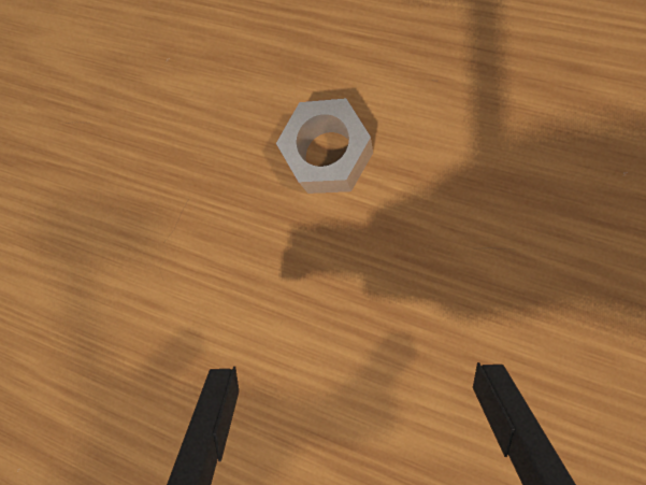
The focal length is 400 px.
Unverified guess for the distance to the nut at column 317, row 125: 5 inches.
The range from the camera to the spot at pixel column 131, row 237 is 9 inches.
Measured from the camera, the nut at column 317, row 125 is 8 inches away.
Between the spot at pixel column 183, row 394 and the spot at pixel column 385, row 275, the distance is 5 inches.
